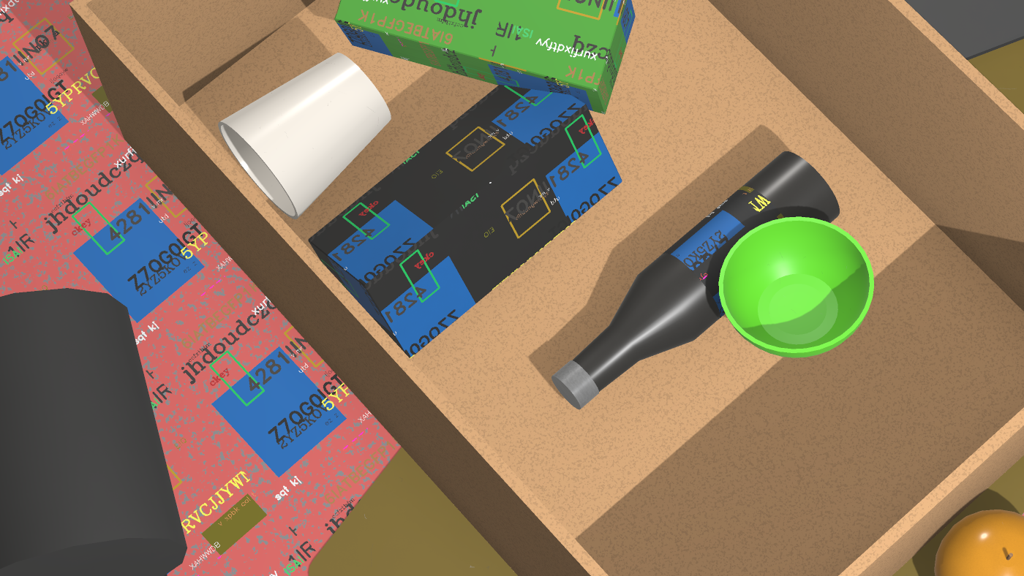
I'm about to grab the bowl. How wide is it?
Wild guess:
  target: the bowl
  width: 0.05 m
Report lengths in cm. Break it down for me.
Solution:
Distance ≈ 158.5 cm
Opposite edges: (744, 338), (848, 234)
Span in the image = √((848 - 744)² + (338 - 234)²) = 147 px
Focal length ≈ 2350 px
Physical span = distance · span in the image / focal length = 158.5 · 147 / 2350 = 9.9 cm
